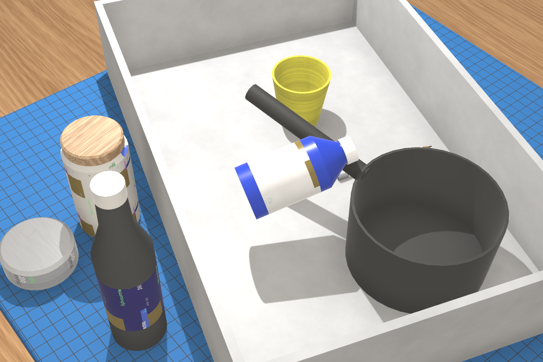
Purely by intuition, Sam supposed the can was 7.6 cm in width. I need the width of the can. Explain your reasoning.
Distance from the camera ~ 84.2 cm
Opposite edges: (3, 267), (74, 239)
Size in the image = sqrt((74 - 3)**2 + (267 - 239)**2) = 76 px
Focal length ~ 750 px
Real size = distance from the camera * size in the image / focal length = 84.2 * 76 / 750 = 8.5 cm
